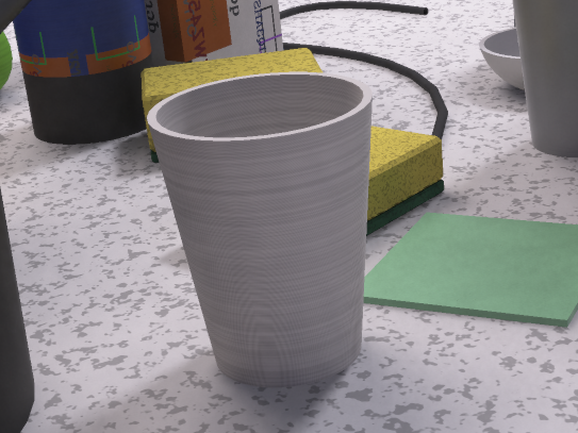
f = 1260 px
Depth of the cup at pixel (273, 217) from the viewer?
around 40.4 cm
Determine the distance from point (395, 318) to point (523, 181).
around 14.9 cm
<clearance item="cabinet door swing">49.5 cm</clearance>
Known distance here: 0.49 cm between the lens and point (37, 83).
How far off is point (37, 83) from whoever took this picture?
That 0.49 cm doesn't fit this picture. I'd estimate 71.8 cm.
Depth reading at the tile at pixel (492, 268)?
around 50.1 cm
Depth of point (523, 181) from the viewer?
around 59.5 cm
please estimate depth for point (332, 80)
around 44.8 cm
